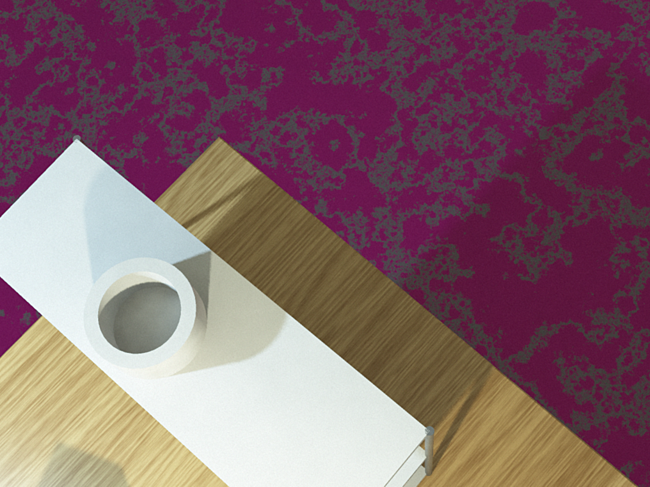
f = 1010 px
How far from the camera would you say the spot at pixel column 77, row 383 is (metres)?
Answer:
1.269 metres
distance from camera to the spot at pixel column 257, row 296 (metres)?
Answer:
0.939 metres
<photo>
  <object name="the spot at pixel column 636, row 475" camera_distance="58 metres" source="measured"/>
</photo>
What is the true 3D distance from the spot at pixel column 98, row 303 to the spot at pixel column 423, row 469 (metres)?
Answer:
0.474 metres
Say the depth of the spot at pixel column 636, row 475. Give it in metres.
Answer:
That 58 metres doesn't fit this picture. I'd estimate 2.07 metres.
